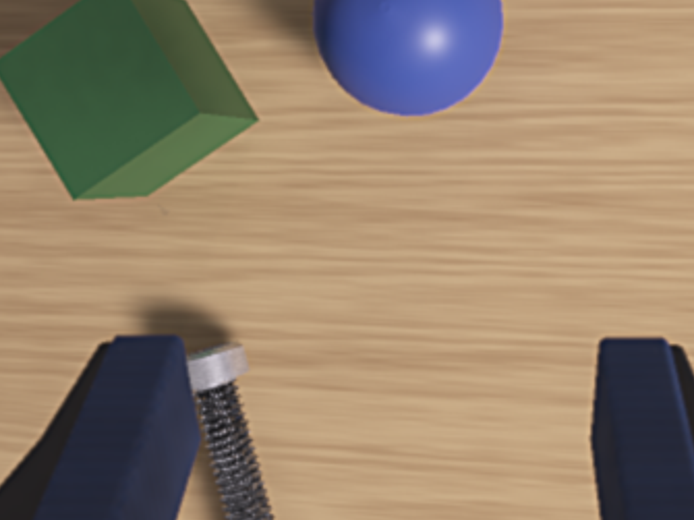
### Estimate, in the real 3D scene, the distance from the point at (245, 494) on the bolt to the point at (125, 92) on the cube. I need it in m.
0.101 meters

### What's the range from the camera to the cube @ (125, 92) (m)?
0.25 meters

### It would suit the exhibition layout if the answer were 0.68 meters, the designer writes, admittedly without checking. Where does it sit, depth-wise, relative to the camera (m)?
0.25 meters

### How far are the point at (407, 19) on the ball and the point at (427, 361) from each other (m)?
0.089 meters

